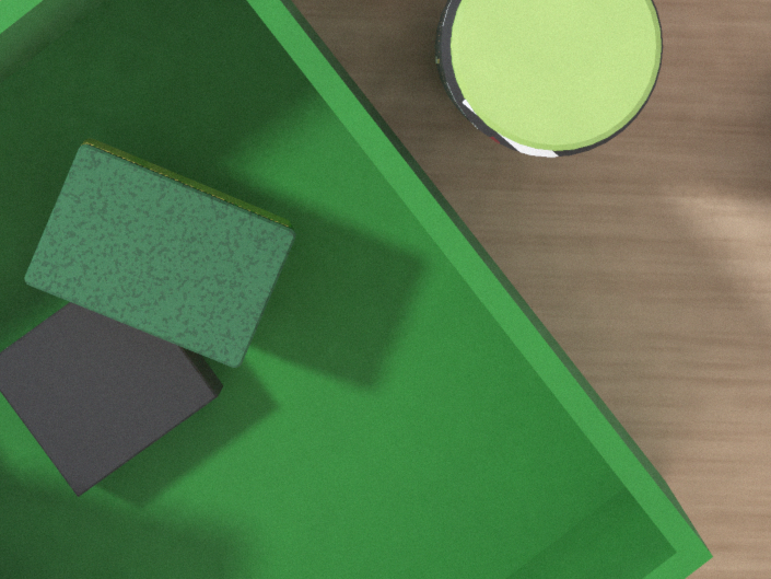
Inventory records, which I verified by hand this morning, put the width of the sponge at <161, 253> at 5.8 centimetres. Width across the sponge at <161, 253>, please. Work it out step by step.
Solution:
True size = 5.8 cm (as stated)
There's nothing to calculate: the width is 5.8 cm.
